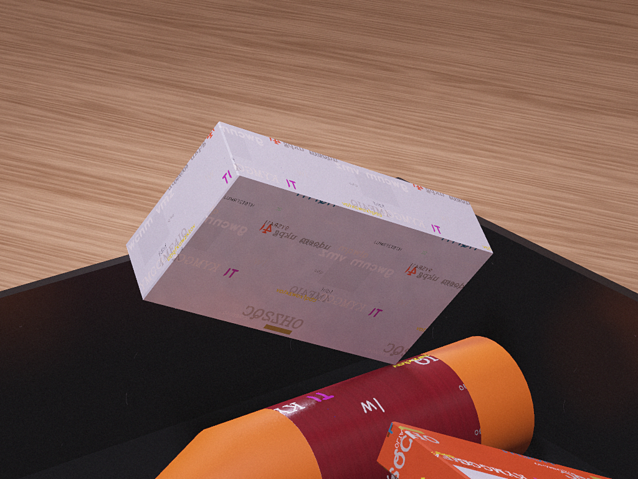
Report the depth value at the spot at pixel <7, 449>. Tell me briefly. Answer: Approximately 1243 mm.
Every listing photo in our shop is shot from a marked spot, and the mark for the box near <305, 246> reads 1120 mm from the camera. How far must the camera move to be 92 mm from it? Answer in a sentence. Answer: That would be 1028 mm.
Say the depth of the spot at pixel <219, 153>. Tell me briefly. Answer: 1087 mm.
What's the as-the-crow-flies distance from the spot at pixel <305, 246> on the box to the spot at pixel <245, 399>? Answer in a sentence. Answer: It comes to 228 mm.
